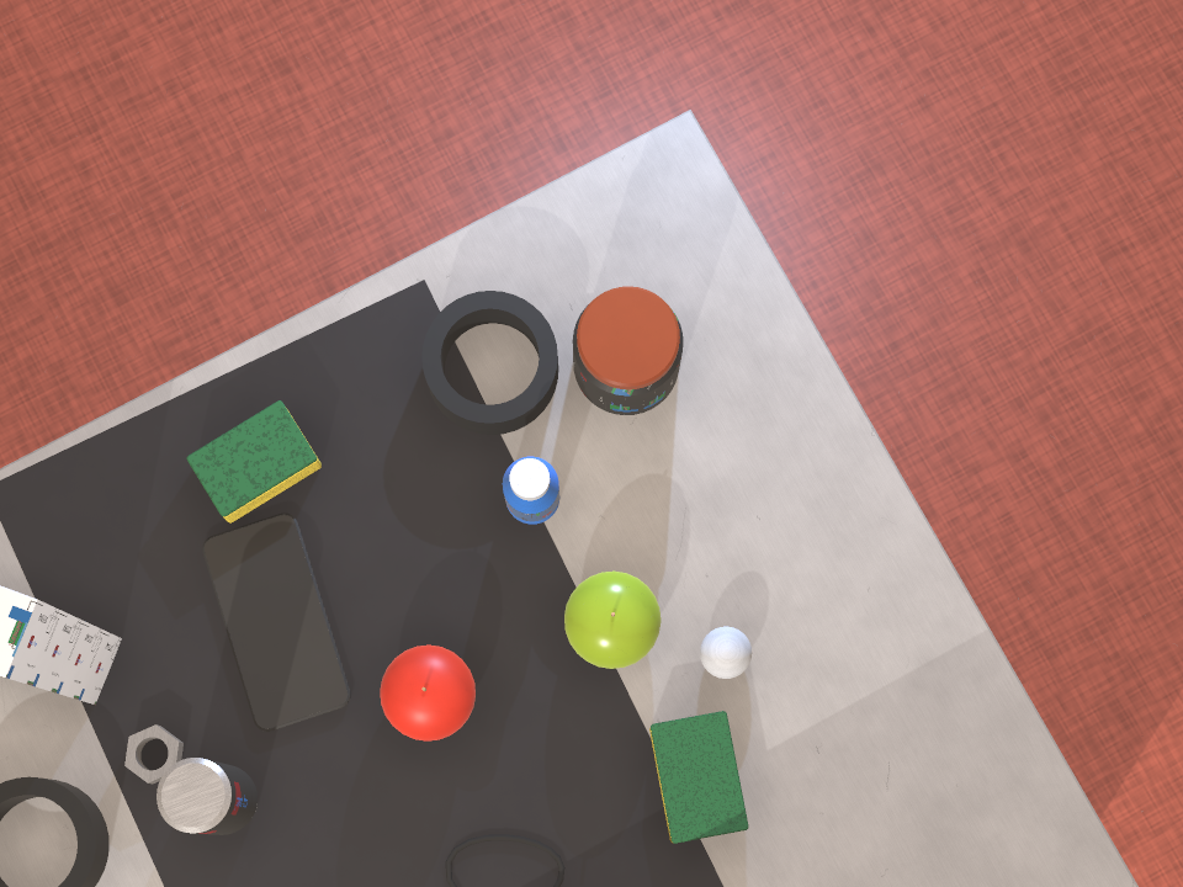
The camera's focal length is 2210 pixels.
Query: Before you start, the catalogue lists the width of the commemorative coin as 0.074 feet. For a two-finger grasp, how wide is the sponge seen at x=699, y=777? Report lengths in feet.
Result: 0.2 feet
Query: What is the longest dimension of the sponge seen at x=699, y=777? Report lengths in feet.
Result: 0.3 feet
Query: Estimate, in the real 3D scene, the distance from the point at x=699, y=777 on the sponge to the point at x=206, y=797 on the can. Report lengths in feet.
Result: 1.2 feet
